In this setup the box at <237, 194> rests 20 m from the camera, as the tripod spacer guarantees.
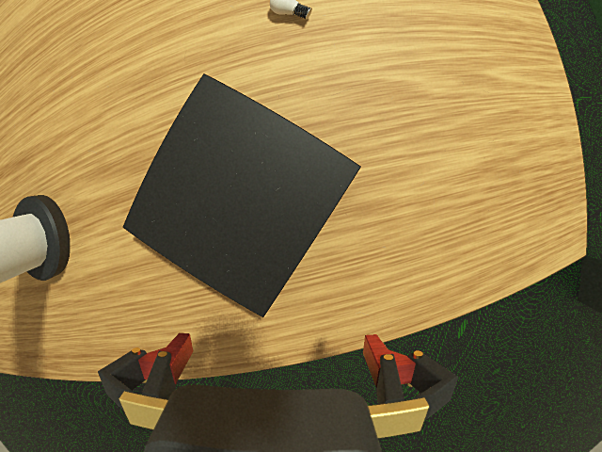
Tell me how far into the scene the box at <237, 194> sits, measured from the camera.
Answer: That 20 m doesn't fit this picture. I'd estimate 19.5 cm.
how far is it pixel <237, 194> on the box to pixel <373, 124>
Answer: around 12 cm
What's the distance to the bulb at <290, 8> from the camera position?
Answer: around 18.5 cm
